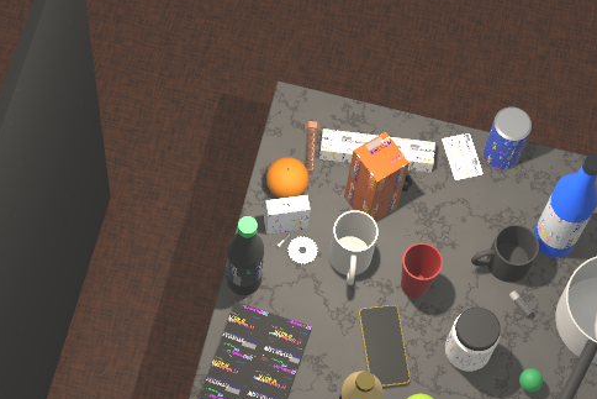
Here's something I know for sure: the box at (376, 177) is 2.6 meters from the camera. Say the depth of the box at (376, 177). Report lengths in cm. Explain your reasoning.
Distance from the camera = 260.0 cm (as stated)
There's nothing to calculate: the depth is 260.0 cm.
